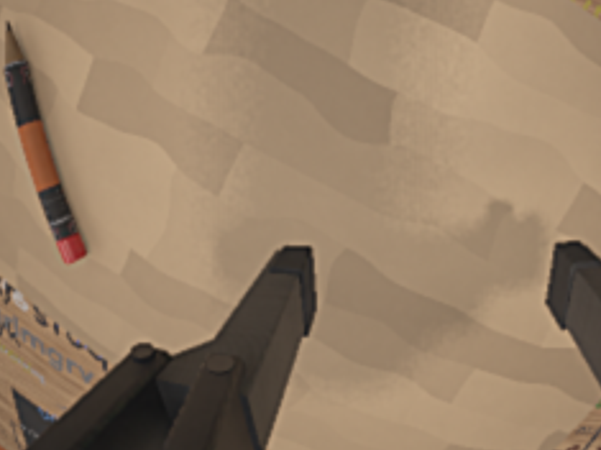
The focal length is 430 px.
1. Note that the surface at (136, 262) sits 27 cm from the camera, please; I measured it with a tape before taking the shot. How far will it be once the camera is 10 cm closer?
17 cm
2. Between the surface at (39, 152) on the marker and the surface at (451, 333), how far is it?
28 cm
